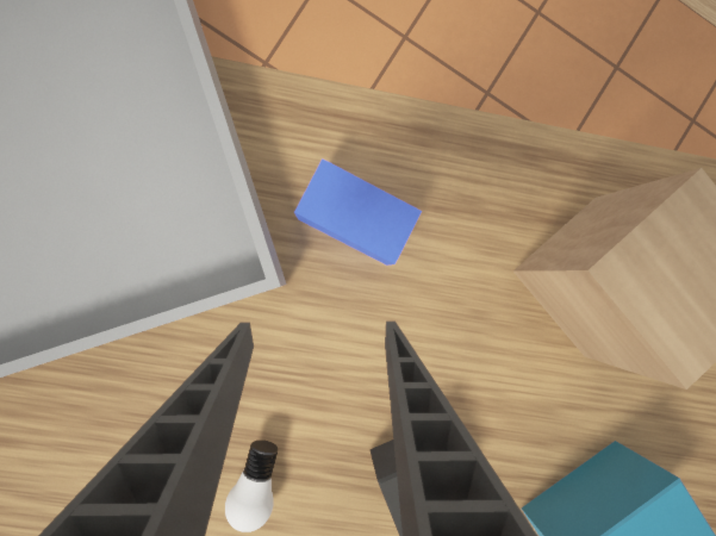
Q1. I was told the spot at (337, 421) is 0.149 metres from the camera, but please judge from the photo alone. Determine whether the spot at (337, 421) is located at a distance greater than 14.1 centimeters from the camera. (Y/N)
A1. Y

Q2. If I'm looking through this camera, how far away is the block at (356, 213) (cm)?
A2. approximately 18.2 centimeters

